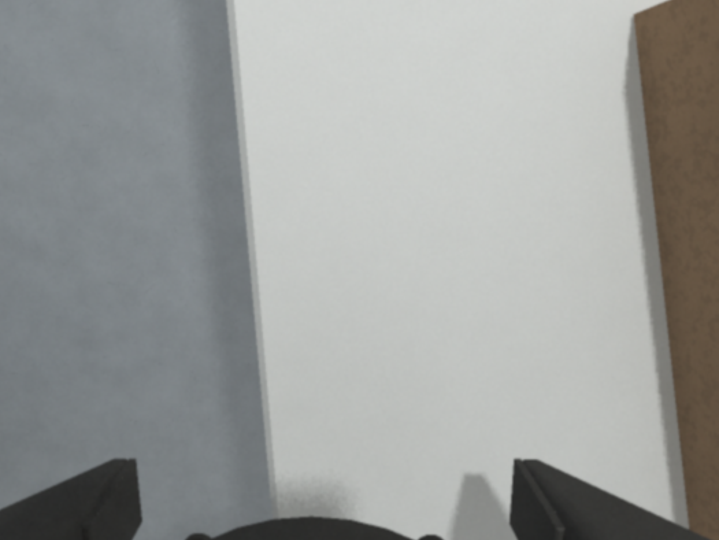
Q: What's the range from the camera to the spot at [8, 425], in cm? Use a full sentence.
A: Relative to the camera, the spot at [8, 425] sits at a depth of 98cm.
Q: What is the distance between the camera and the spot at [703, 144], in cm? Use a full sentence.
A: The distance between the lens and the spot at [703, 144] is 12.9cm.
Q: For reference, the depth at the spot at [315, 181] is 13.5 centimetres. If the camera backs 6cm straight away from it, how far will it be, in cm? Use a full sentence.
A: That would be 19.5cm.
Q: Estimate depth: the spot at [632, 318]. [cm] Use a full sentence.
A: In camera coordinates, the spot at [632, 318] has a depth of 15.2cm.
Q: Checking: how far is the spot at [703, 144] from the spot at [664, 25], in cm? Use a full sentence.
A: Taking depth into account, the spot at [703, 144] and the spot at [664, 25] are 2.7cm apart.
